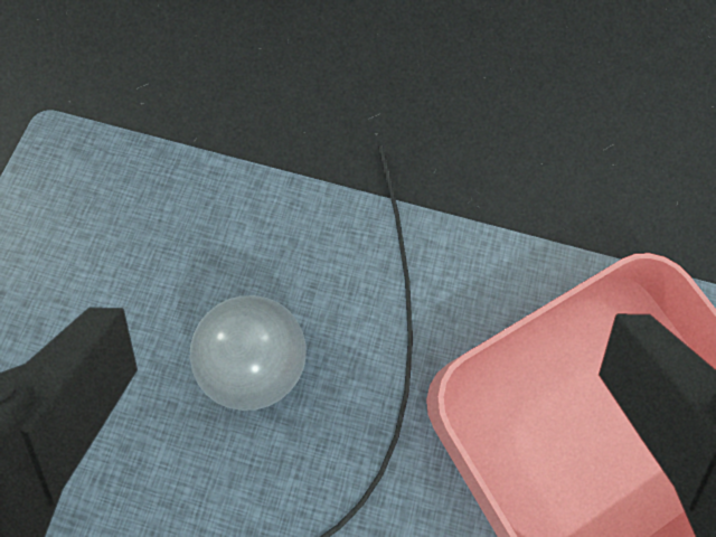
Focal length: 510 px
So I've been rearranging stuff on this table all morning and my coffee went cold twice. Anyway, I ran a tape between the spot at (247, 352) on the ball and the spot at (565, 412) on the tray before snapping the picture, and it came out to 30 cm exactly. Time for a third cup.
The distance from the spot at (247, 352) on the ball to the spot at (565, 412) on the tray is 30 cm.
